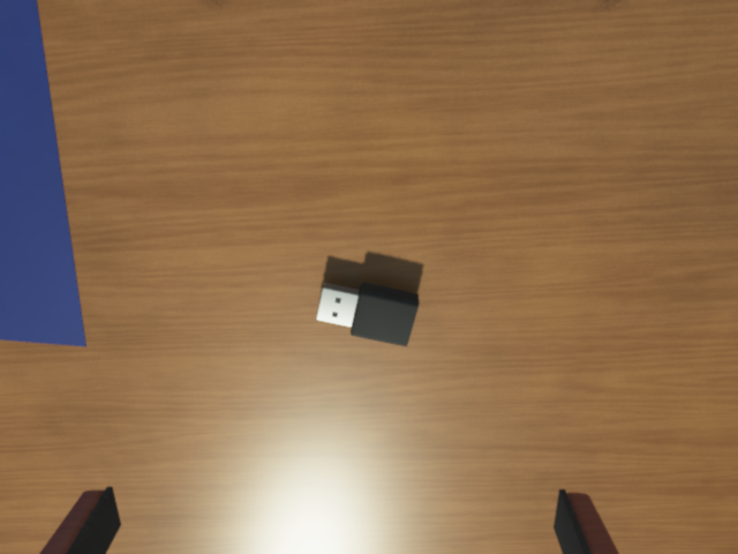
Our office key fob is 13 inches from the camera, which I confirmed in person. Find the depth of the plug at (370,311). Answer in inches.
7.3

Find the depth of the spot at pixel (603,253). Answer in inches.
7.2

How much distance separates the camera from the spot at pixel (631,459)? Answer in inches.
8.5

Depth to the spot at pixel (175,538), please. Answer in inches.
9.4

